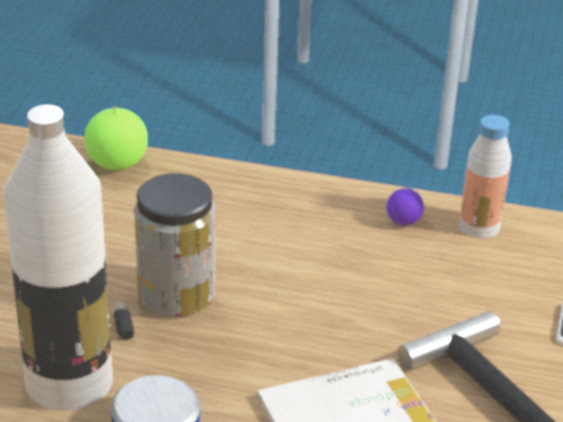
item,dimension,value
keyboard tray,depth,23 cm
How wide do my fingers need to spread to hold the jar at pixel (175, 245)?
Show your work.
Distance ~ 140.7 cm
Endpoints: (136, 244), (214, 244)
Size in pixels = 214 - 136 = 78 px
Focal length ~ 1370 px
Actual size = distance * size in pixels / focal length = 140.7 * 78 / 1370 = 8.0 cm
